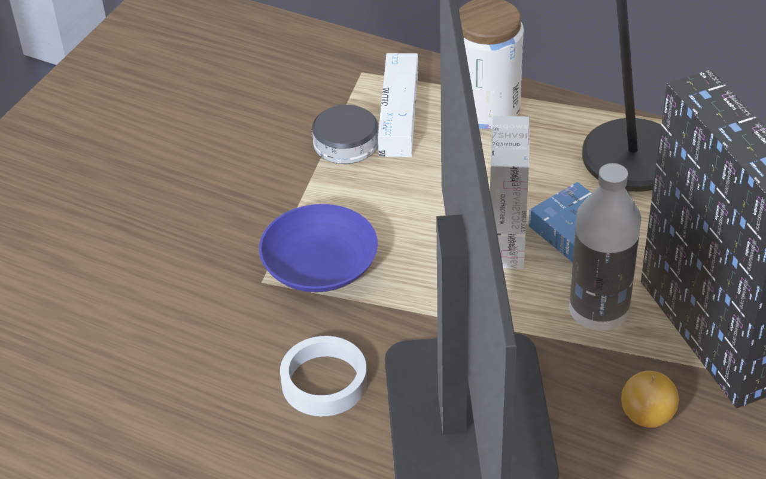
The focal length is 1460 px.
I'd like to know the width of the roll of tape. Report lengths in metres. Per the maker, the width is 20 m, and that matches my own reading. I think there's been a mix-up: it looks like 0.09 m, not 20 m.
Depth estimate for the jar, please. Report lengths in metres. Around 1.83 m
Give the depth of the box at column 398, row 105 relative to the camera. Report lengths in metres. Around 1.9 m
